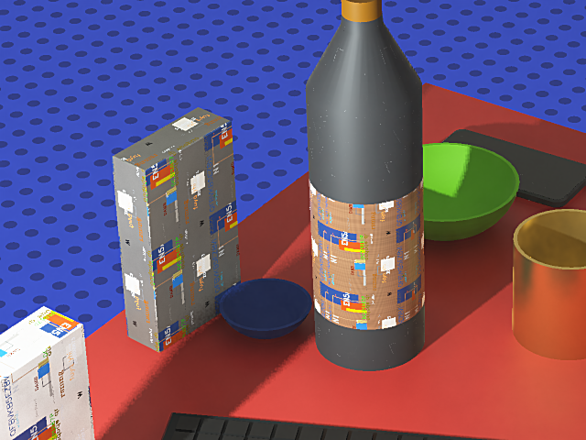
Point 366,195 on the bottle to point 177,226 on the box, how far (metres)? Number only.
0.17
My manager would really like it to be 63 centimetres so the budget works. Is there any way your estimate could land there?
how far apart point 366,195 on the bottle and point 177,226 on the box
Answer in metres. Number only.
0.17
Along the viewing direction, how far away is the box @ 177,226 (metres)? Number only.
1.99
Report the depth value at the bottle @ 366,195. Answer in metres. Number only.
1.91
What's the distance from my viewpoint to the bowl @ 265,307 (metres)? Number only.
2.07
